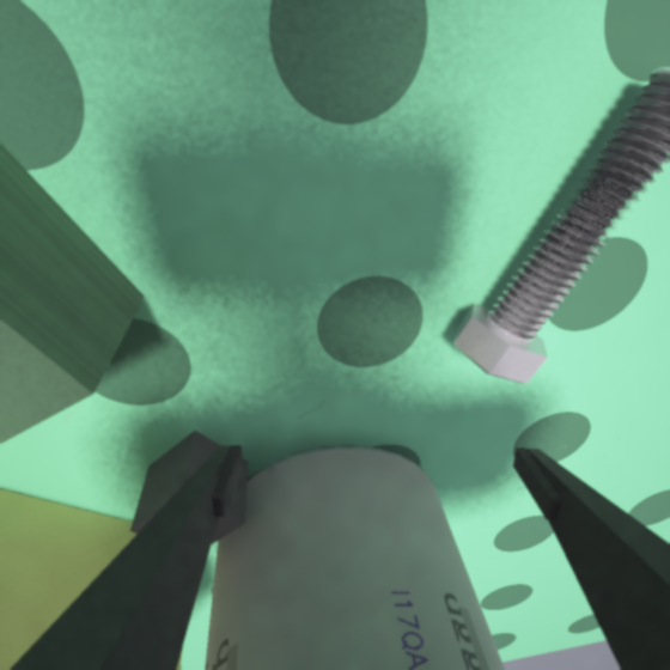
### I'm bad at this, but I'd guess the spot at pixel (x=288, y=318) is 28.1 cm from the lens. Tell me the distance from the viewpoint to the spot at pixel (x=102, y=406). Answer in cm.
10.6

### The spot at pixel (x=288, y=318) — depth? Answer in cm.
9.9

